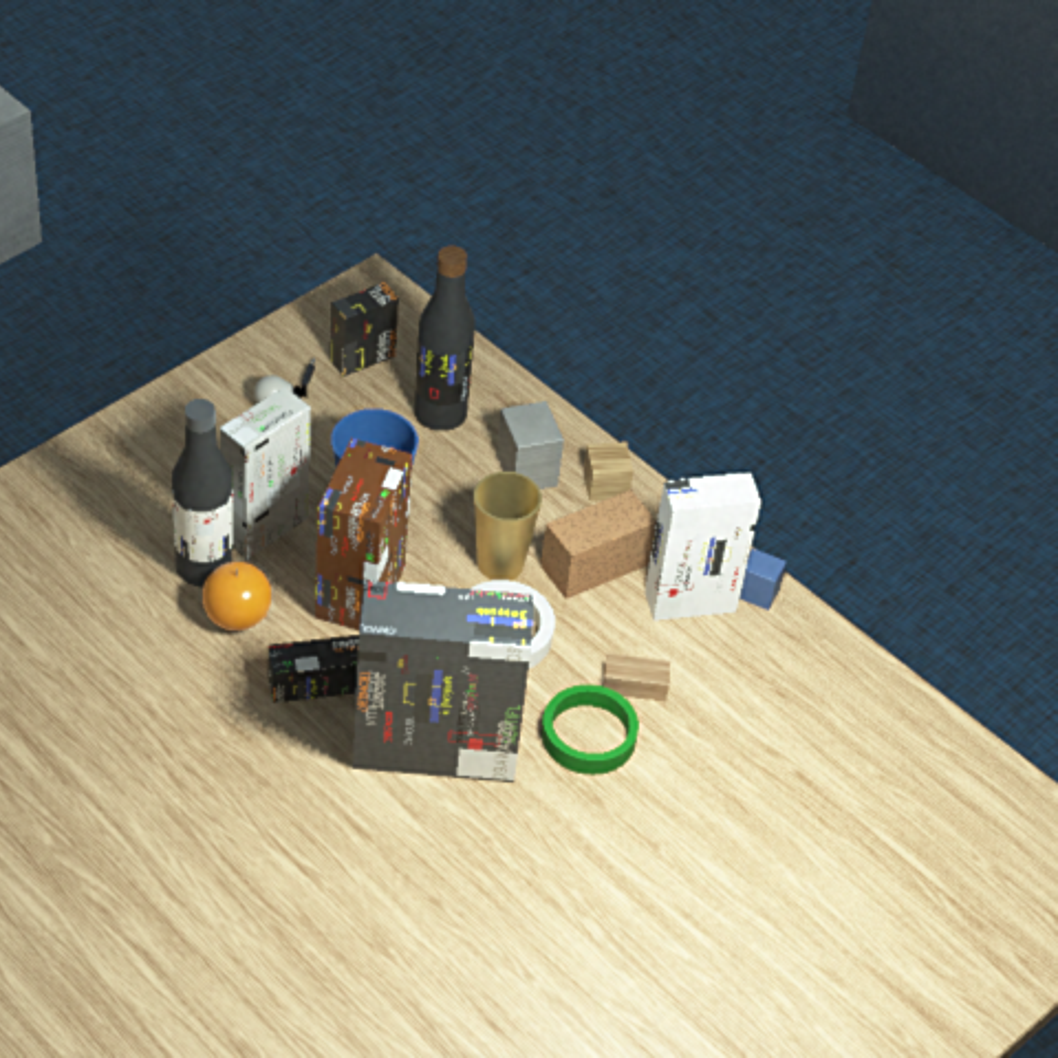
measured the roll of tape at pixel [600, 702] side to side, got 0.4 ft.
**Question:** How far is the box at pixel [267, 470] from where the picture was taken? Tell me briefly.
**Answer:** 10.8 ft.

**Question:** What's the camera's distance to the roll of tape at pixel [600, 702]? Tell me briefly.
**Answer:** 10.6 ft from the camera.

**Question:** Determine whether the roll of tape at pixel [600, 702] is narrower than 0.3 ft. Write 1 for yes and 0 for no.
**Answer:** 0

